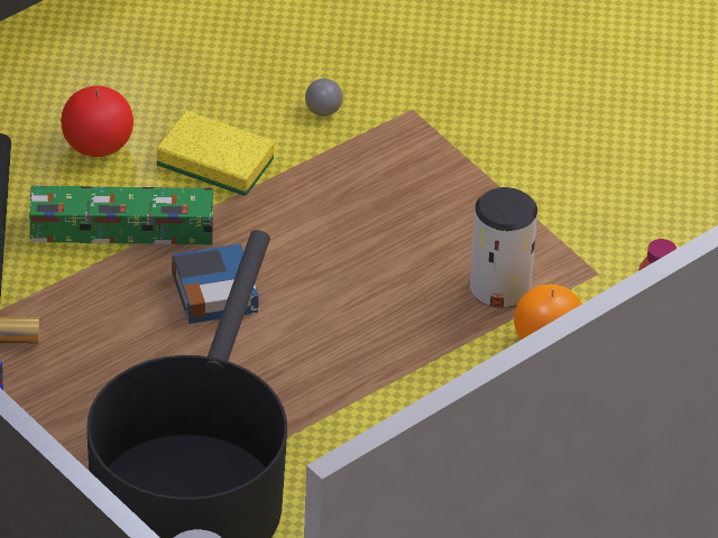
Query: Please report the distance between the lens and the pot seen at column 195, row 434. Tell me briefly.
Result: Around 13.8 feet.
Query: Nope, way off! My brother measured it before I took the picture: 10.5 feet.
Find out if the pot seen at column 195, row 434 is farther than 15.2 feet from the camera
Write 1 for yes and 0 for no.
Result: 0
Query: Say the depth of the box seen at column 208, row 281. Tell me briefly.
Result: 10.8 feet from the camera.
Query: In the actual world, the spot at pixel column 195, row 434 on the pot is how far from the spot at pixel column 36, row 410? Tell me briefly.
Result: 0.4 feet
